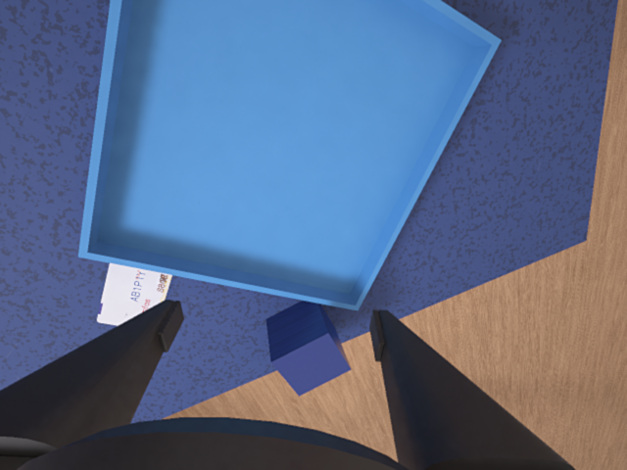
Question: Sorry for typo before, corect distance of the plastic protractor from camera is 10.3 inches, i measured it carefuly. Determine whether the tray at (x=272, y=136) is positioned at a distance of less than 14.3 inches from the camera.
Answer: Yes

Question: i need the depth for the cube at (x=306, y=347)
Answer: ~11.8 inches

